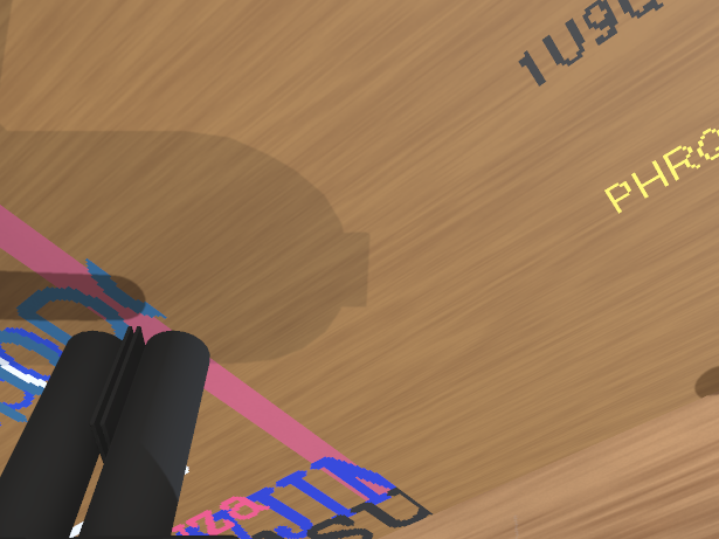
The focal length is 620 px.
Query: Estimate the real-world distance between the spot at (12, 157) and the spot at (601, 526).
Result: 18.6 centimetres
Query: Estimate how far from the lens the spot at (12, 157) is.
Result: 10.6 centimetres
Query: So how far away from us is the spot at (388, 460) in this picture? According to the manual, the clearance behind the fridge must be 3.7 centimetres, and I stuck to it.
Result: 16.4 centimetres
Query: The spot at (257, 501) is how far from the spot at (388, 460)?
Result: 4 centimetres
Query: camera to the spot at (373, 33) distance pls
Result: 9.6 centimetres
